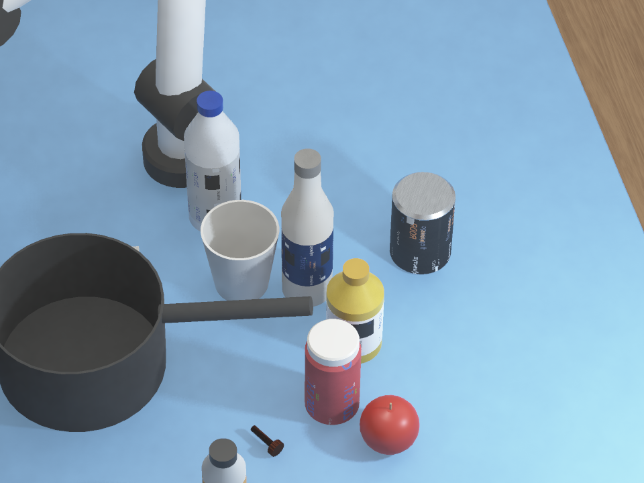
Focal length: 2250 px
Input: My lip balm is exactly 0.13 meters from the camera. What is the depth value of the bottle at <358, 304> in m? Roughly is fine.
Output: 2.5
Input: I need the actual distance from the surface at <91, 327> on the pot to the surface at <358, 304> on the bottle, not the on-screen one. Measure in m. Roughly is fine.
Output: 0.3
